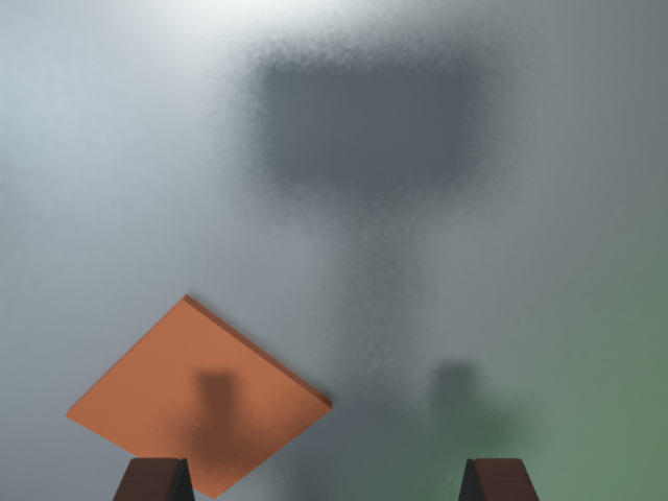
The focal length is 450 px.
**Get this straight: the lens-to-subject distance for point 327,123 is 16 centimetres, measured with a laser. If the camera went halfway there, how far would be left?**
8 centimetres

